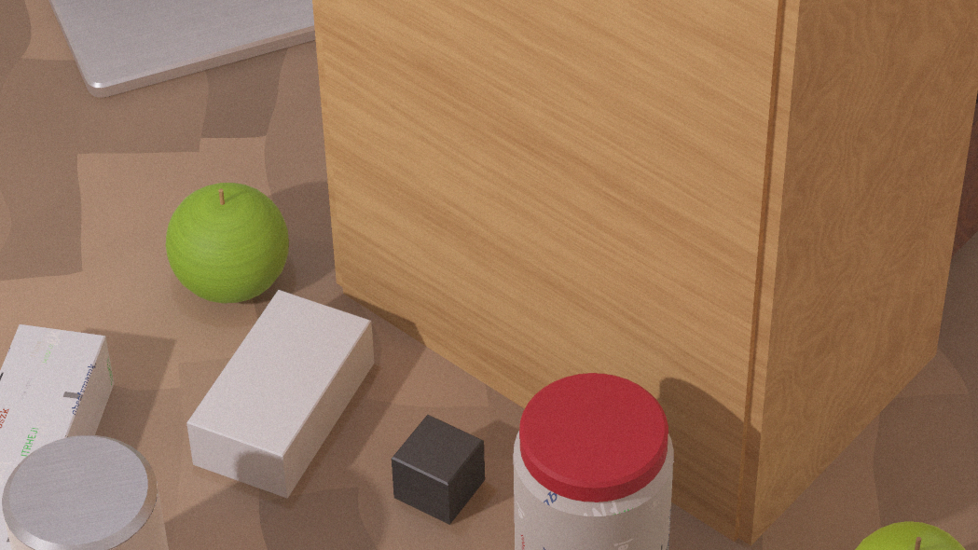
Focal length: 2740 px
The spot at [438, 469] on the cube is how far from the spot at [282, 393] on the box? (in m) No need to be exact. ~0.1 m
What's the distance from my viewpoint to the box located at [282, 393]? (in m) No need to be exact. ~1.4 m
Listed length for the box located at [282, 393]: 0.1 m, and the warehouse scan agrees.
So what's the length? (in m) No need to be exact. 0.1 m
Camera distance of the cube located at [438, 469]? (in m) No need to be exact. ~1.3 m
